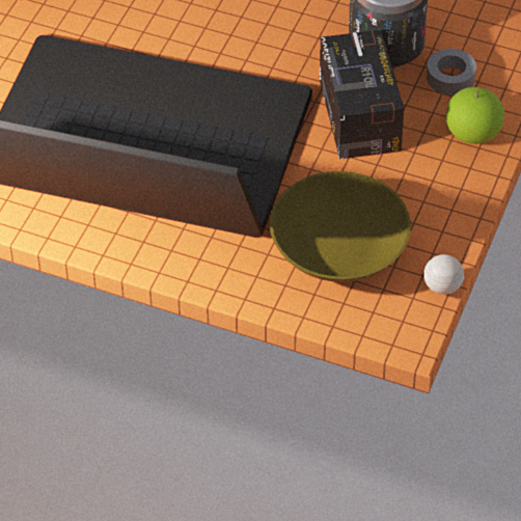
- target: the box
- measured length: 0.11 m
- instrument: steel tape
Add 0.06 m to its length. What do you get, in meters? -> 0.17 m
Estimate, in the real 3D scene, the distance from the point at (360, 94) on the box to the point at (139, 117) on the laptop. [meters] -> ~0.2 m
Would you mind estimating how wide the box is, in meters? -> ~0.07 m
